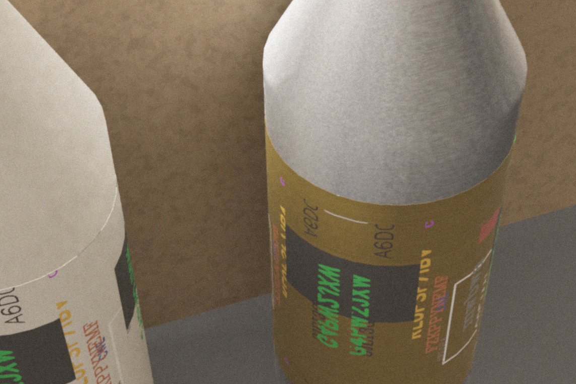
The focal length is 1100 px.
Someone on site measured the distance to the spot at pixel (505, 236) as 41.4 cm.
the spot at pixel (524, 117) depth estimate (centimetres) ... 37.8
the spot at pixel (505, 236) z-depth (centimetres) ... 41.4
